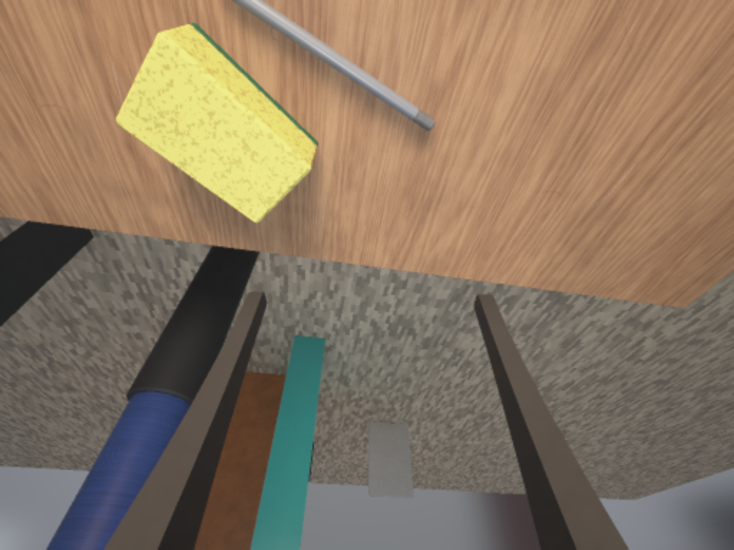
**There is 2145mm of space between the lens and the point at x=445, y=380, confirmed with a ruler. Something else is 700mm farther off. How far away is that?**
2845mm

